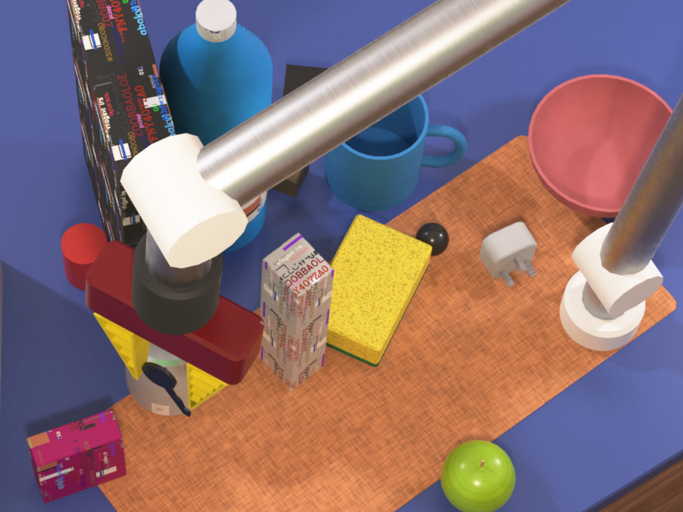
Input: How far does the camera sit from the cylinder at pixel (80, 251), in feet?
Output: 5.8 feet
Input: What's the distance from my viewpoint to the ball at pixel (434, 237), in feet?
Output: 6 feet
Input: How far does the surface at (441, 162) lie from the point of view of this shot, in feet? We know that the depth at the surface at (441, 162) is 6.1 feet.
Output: 6.1 feet
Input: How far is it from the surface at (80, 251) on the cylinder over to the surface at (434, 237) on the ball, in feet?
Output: 1 foot
